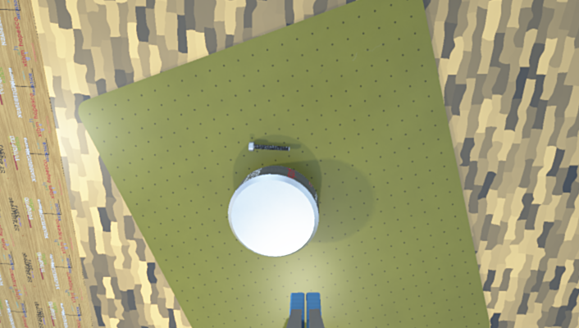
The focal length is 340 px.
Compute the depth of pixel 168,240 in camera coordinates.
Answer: Approximately 14.7in.
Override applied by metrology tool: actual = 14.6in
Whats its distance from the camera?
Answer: 14.6in.
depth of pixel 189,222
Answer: Approximately 14.3in.
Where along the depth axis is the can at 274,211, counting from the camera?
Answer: Approximately 12.3in.
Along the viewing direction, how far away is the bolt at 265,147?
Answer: Approximately 12.8in.
